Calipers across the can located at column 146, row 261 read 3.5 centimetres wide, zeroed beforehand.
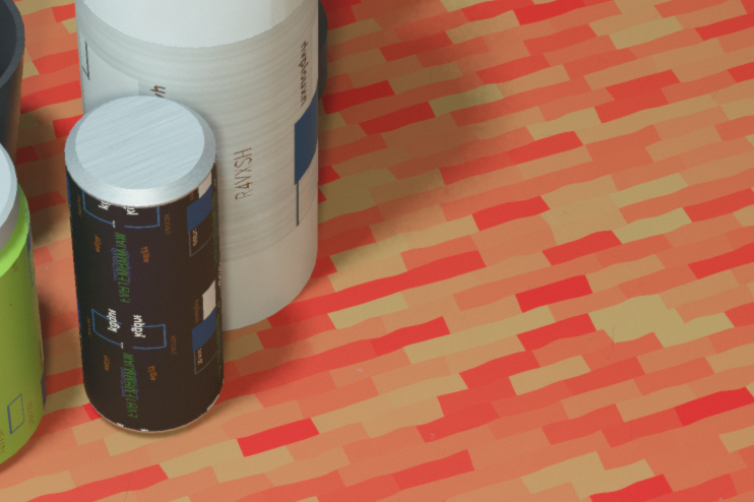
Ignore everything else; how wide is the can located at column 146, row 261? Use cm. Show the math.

Actual size = 3.5 cm (as stated)
There's nothing to calculate: the width is 3.5 cm.
